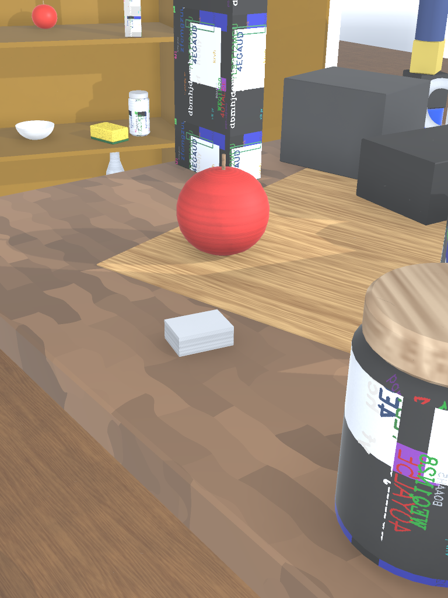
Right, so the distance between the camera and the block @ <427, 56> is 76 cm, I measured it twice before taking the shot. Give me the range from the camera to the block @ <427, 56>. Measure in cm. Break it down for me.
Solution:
Depth = 76.0 cm, as given
So the depth is 76.0 cm.
